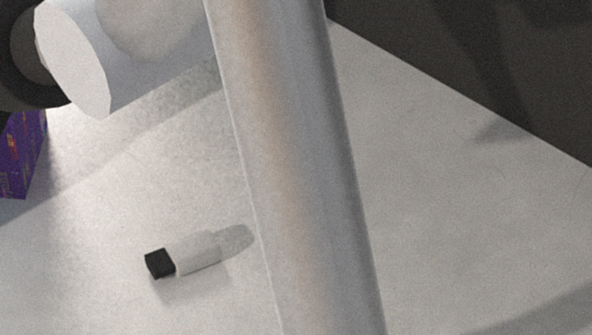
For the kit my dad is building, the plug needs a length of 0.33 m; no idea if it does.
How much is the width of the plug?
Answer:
0.03 m wide.
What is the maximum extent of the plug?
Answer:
Probably 0.06 m.
